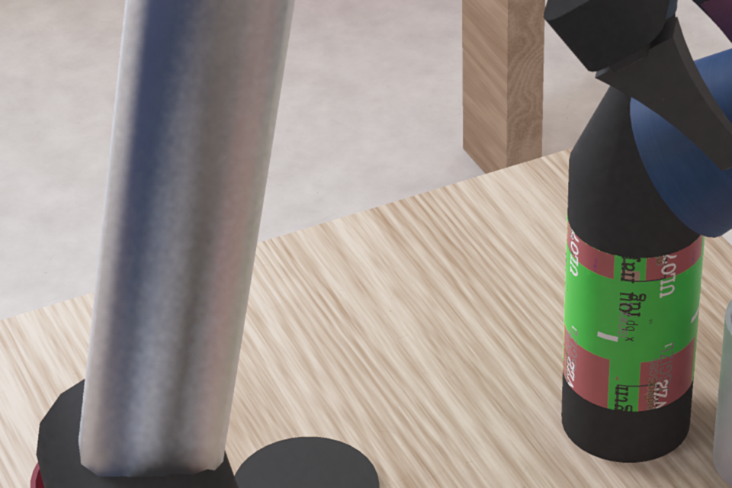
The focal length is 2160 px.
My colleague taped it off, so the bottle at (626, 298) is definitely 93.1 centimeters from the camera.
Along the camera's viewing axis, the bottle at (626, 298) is 93.1 centimeters out.
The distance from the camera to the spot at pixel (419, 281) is 110 centimeters.
